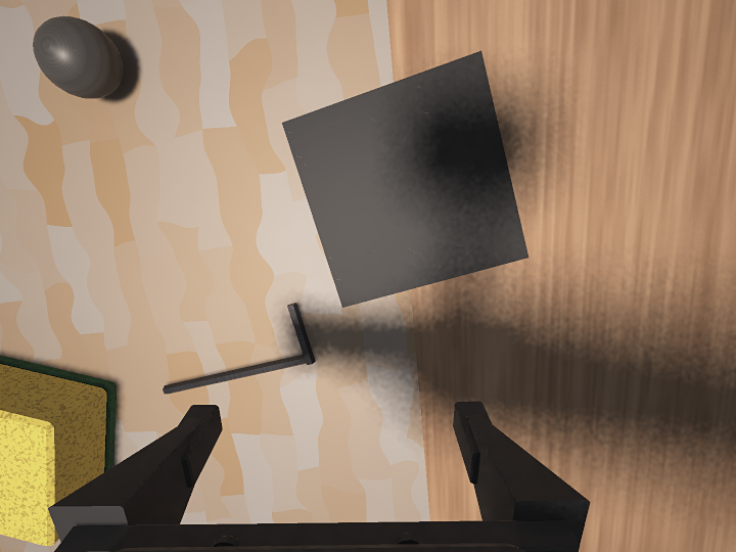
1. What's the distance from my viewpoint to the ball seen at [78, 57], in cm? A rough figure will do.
14 centimeters, roughly.
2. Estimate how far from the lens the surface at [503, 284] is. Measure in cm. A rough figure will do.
Its depth is about 17 centimeters.
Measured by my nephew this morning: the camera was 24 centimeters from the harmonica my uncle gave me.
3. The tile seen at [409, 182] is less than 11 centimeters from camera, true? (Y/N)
N.
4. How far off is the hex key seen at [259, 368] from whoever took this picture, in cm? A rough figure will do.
About 19 centimeters from the camera.
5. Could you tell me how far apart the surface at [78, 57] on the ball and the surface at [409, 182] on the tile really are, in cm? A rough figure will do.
About 14 centimeters apart.
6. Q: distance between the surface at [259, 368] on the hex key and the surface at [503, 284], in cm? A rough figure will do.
Estimated: 13 centimeters.
